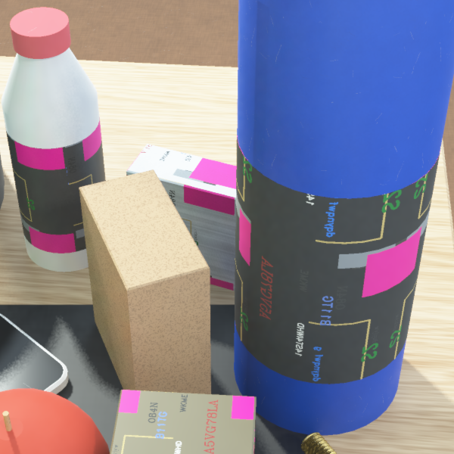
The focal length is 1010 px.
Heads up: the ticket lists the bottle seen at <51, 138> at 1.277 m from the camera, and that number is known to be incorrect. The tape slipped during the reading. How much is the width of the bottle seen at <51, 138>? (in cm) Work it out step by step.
Depth: about 55.4 cm
Opposite edges: (8, 144), (100, 134)
Span in pixels = sqrt((100 - 8)^2 + (144 - 134)^2) = 93 px
Real span = depth * span in pixels / focal length = 55.4 * 93 / 1010 = 5.1 cm
